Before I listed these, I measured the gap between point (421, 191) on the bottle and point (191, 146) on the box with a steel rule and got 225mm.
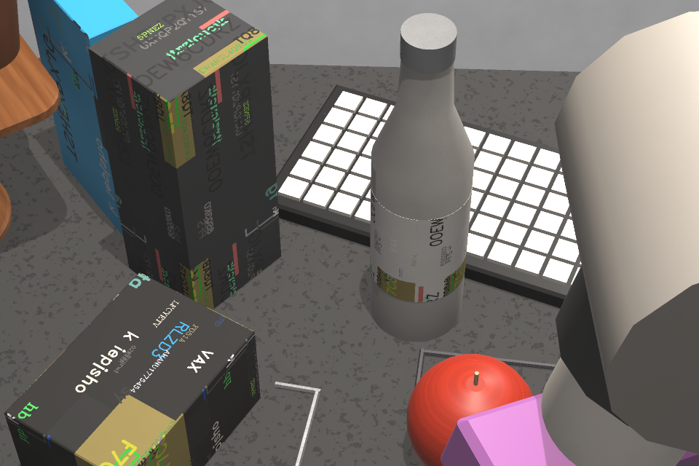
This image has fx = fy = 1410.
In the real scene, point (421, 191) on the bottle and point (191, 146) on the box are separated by 225mm, point to point.
